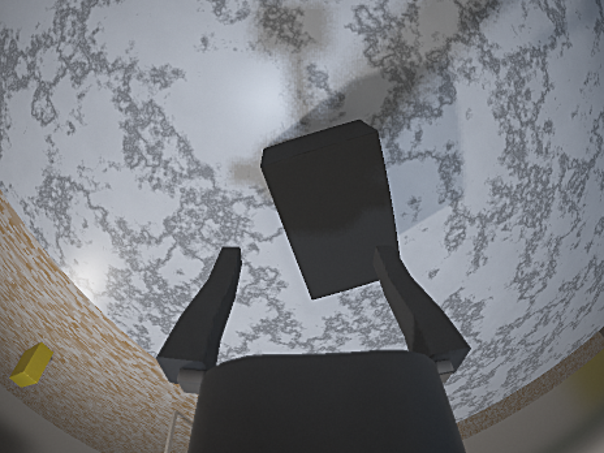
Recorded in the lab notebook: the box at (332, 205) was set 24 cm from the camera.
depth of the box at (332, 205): 24 cm
